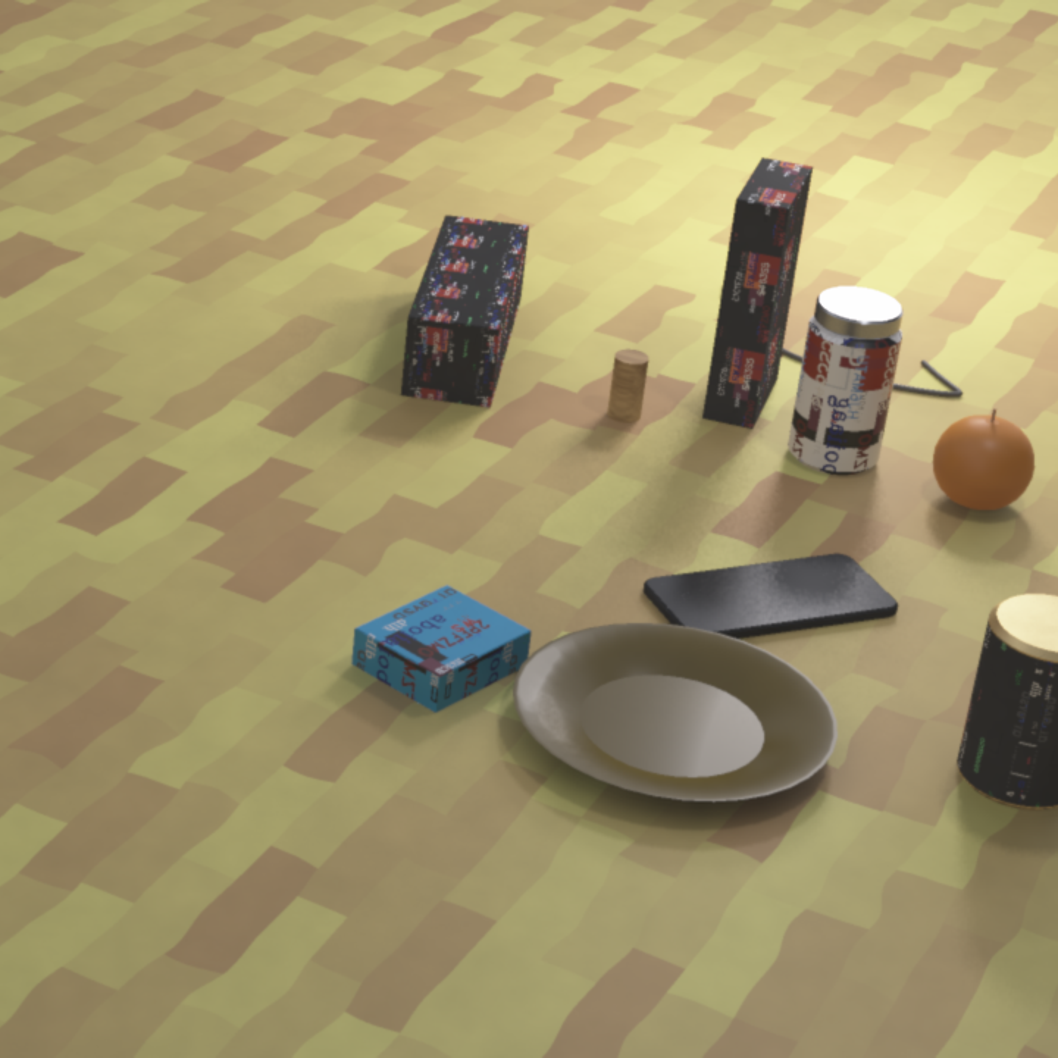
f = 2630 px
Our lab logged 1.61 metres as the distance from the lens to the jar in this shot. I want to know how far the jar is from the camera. 1.61 metres.
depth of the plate 1.39 metres.
